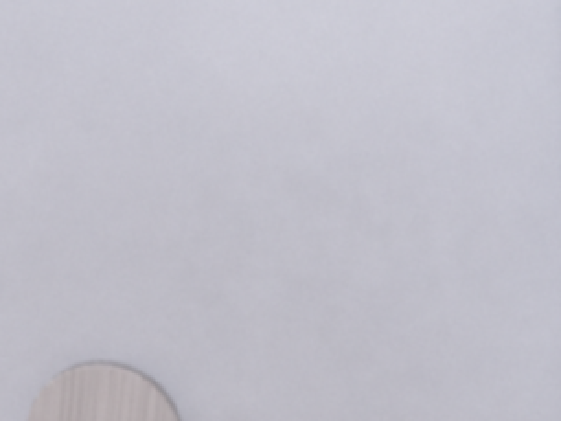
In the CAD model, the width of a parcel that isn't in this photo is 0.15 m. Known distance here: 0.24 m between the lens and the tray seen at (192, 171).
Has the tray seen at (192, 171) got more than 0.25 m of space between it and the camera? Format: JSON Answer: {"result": false}
